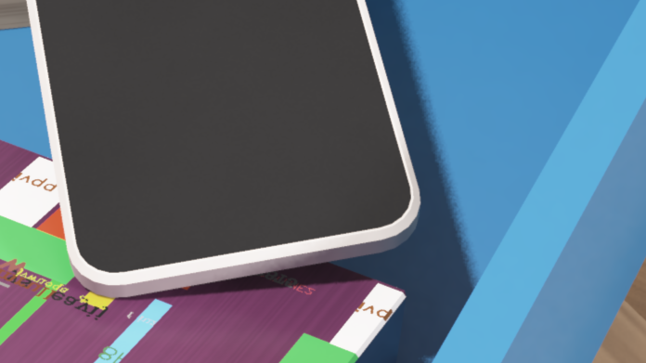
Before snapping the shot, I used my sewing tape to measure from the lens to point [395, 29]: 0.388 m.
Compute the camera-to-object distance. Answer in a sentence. It's 0.388 m away.
